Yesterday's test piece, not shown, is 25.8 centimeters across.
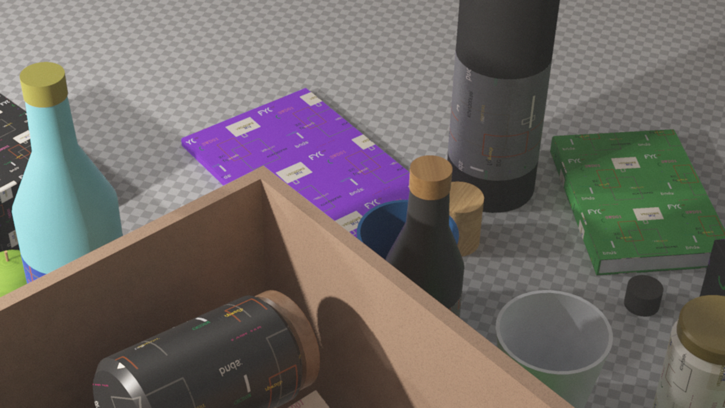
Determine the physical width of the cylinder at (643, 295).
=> 3 centimeters
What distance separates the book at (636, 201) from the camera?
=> 119.6 centimeters
